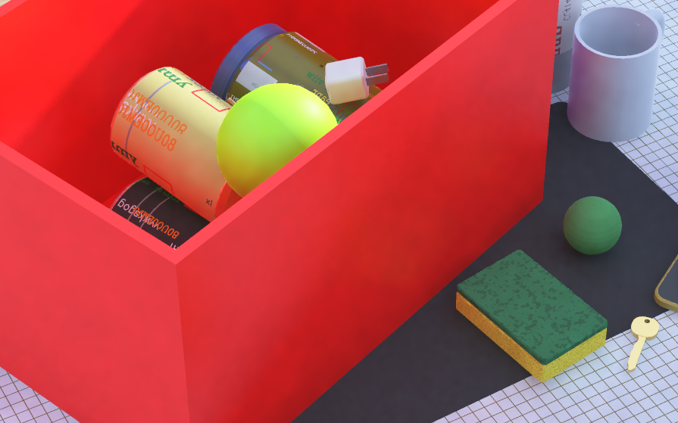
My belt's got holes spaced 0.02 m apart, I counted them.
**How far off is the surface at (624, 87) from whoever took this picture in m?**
1.52

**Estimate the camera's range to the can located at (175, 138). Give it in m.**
1.35

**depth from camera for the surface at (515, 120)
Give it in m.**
1.41

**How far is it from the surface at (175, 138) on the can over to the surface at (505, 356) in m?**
0.28

